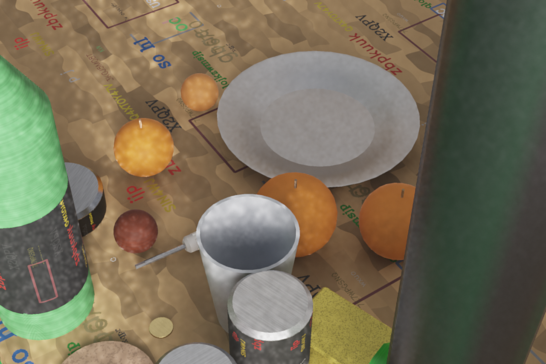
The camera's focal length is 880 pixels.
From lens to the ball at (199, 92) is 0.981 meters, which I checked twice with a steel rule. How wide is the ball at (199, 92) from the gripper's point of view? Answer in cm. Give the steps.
Distance = 98.1 cm (as stated)
Opposite edges: (186, 105), (212, 79)
Size in the image = √((212 - 186)² + (105 - 79)²) = 37 px
Actual size = distance · size in the image / focal length = 98.1 · 37 / 880 = 4.1 cm
